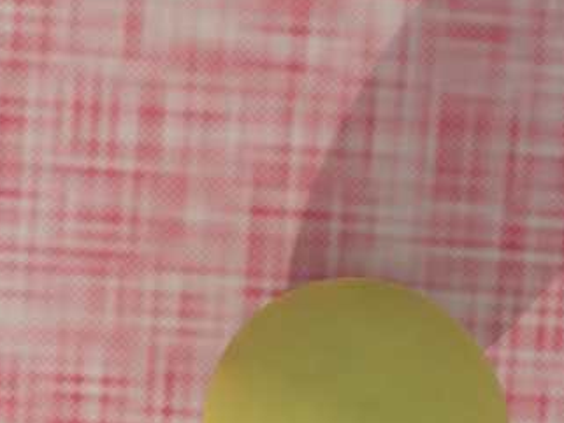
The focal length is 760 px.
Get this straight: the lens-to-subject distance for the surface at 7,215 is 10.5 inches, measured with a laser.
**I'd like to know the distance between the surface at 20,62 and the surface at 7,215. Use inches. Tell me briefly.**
The distance from the surface at 20,62 to the surface at 7,215 is 2.1 inches.

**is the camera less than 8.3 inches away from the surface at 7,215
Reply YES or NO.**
NO

